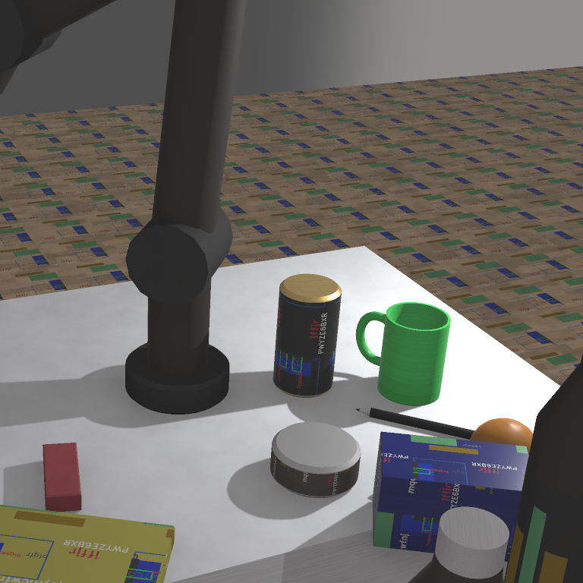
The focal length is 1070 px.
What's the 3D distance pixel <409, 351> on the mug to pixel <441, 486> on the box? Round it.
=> Roughly 25 cm.
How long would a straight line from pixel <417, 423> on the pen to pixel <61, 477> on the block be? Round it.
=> Roughly 38 cm.
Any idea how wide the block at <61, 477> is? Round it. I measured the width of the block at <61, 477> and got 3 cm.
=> 3 cm.
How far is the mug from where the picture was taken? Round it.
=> Roughly 106 cm.
